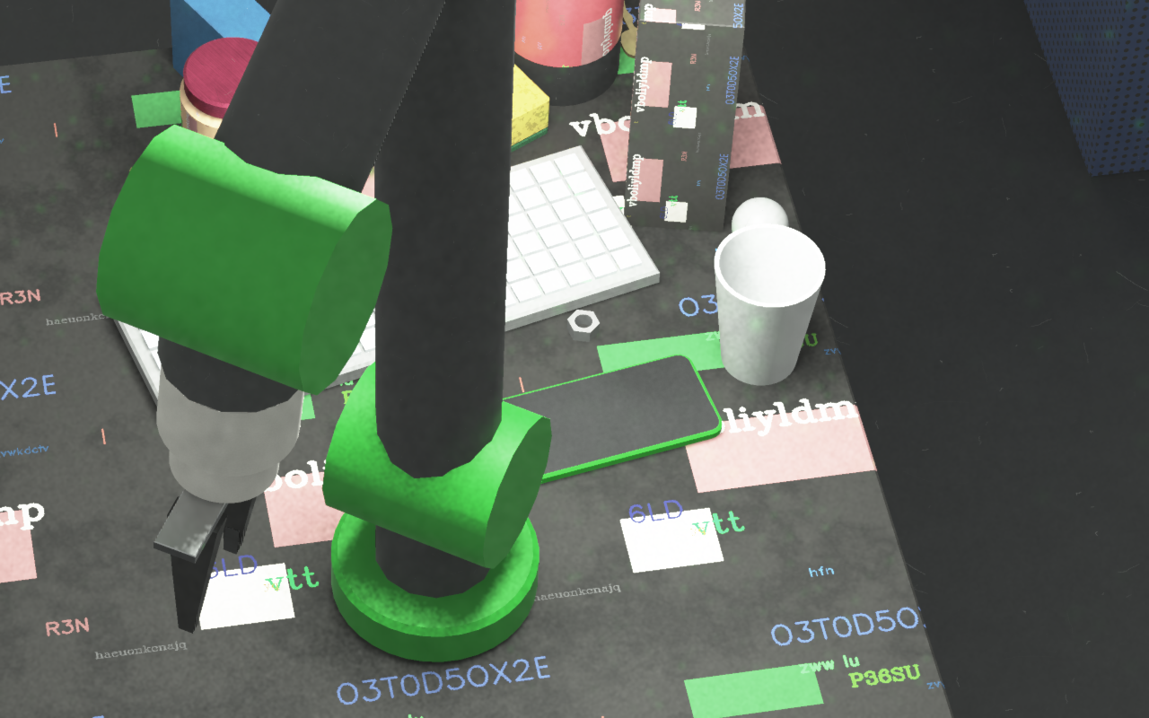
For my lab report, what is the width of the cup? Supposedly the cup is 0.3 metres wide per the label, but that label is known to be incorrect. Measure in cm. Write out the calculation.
Depth ≈ 265.1 cm
Opposite edges: (717, 304), (814, 304)
Size in pixels = 814 - 717 = 97 px
Focal length ≈ 4000 px
Real size = depth × size in pixels / focal length = 265.1 × 97 / 4000 = 6.4 cm
